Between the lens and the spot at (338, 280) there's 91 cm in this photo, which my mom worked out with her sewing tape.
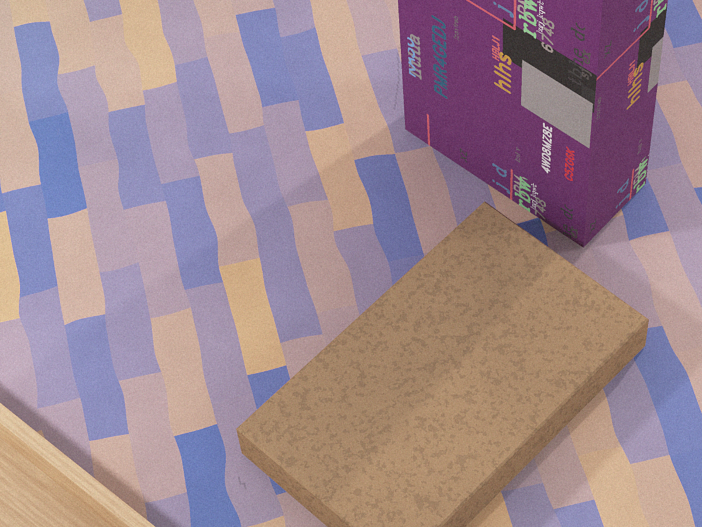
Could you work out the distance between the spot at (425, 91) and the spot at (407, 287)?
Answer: 10.5 cm
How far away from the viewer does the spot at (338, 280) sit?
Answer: 91 cm
